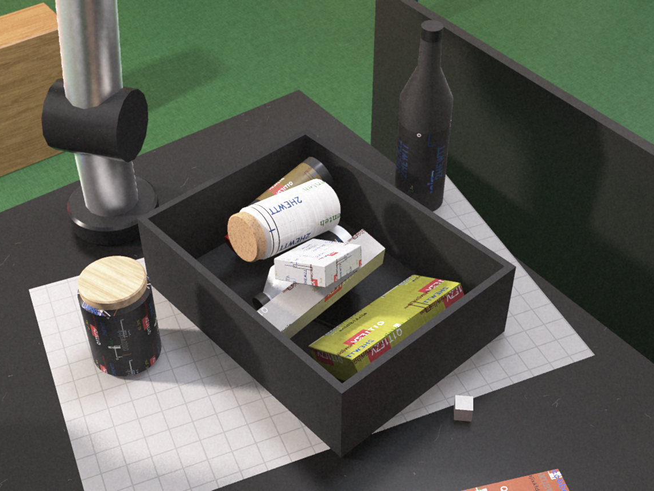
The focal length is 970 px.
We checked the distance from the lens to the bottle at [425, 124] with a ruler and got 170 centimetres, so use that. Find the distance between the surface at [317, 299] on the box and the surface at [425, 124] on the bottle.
Approx. 39.5 centimetres.

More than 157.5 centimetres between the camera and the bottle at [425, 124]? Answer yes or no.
Yes.

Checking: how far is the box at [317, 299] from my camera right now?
Approx. 152.1 centimetres.

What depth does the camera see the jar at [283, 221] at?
Approx. 153.9 centimetres.

